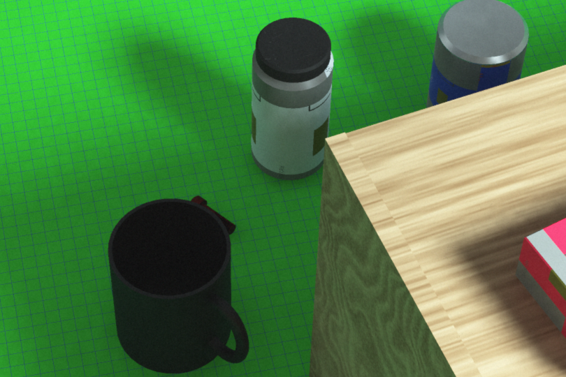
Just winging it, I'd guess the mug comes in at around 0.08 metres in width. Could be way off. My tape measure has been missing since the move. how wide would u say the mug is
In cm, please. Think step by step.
Distance from the camera ≈ 119.5 cm
Edge pixels: (113, 296), (230, 275)
Span in pixels = √((230 − 113)² + (296 − 275)²) = 119 px
Focal length ≈ 1620 px
True span = distance from the camera × span in pixels ÷ focal length = 119.5 × 119 ÷ 1620 = 8.8 cm
